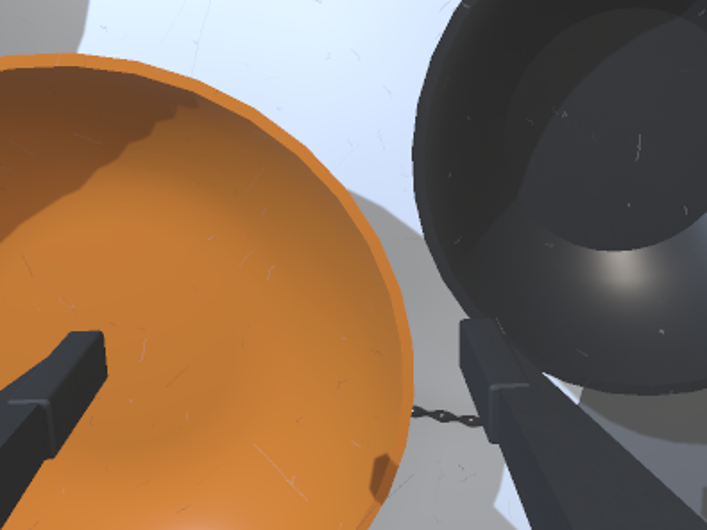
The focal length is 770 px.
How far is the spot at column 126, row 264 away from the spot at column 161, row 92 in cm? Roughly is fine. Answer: 6 cm
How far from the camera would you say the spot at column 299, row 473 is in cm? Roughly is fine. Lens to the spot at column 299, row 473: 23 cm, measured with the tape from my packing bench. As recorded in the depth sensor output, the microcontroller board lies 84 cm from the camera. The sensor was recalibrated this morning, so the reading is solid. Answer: 23 cm, going by the figure you gave.
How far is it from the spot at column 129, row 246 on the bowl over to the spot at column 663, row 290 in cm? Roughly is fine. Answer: I get 15 cm.
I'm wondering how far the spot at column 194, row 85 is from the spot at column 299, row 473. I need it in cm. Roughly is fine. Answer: I get 12 cm.
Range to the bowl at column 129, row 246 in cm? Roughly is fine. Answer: Depth: 22 cm.
